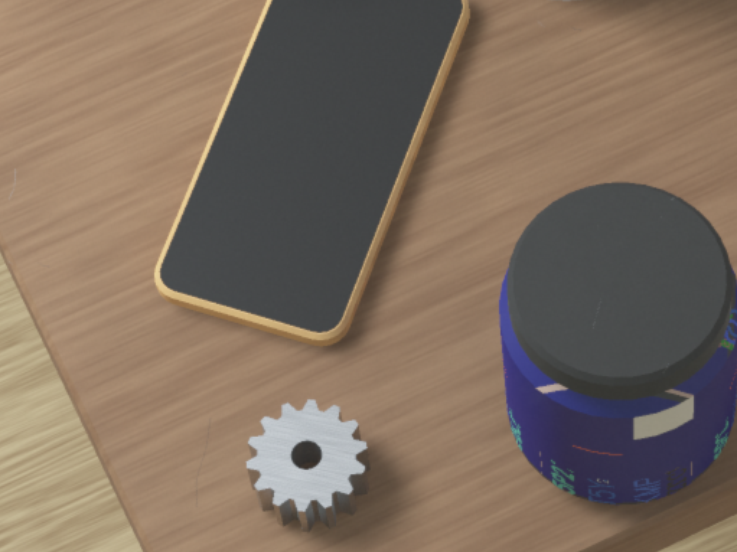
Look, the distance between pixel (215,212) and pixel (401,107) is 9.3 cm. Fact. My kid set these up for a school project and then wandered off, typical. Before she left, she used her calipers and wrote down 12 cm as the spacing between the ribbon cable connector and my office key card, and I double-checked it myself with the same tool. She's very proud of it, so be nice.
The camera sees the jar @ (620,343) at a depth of 139.1 cm.
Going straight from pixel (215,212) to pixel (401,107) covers 9.3 cm.
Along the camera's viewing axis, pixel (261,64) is 158.3 cm out.
